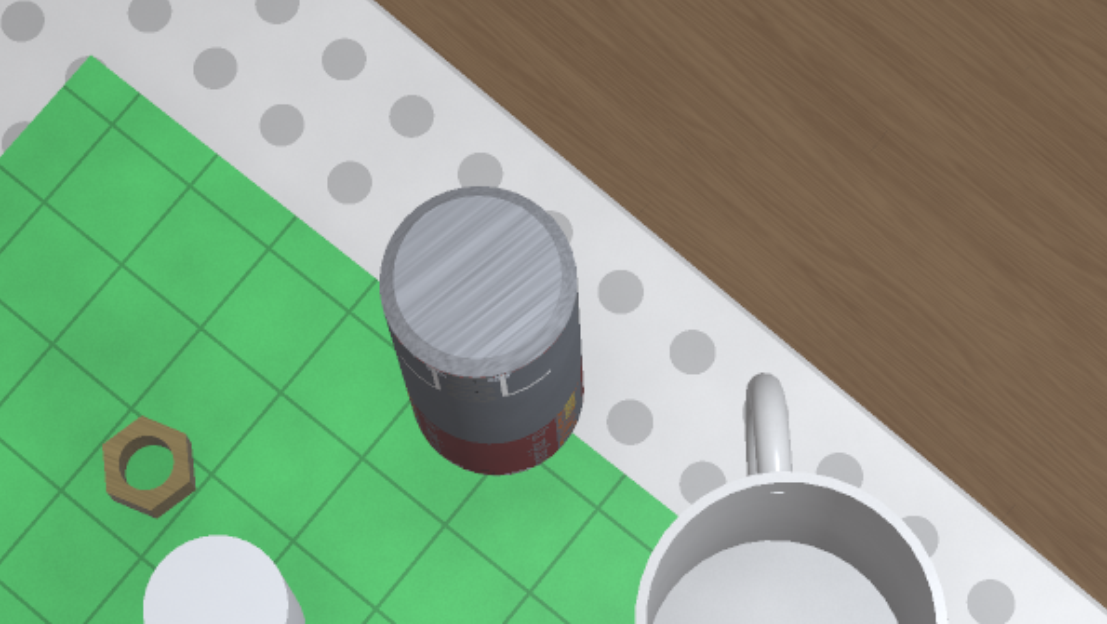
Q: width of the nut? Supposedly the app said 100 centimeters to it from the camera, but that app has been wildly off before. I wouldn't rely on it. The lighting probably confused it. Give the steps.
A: Depth ≈ 92.2 cm
Edge pixels: (109, 496), (187, 438)
Span in pixels = √((187 - 109)² + (496 - 438)²) = 97 px
Focal length ≈ 3040 px
Physical span = depth · span in pixels / focal length = 92.2 · 97 / 3040 = 2.9 cm
